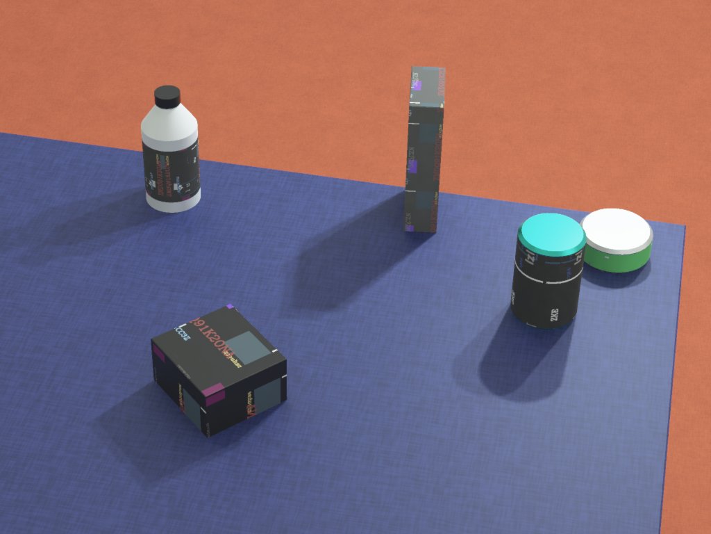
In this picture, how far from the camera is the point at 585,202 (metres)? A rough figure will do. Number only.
3.3
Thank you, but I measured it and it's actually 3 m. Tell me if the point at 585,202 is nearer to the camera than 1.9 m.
no
